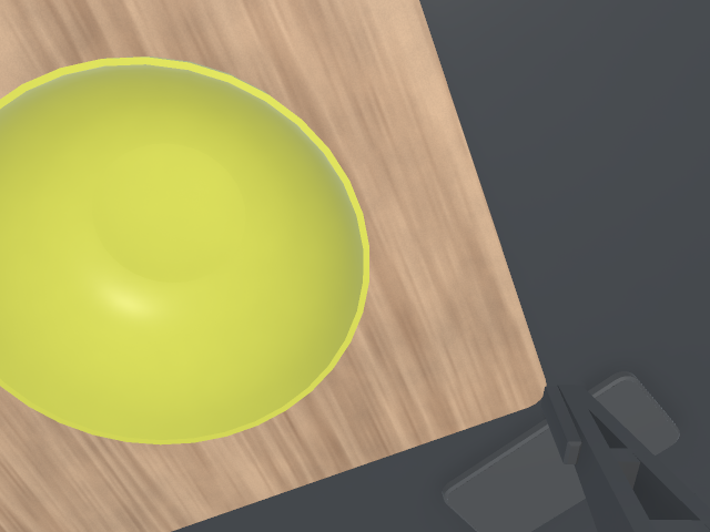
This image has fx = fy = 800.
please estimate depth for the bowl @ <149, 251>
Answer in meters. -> 0.419 m.
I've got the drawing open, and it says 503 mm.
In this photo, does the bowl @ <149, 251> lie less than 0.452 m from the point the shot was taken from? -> No.
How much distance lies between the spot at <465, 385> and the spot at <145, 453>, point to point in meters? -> 0.242 m.
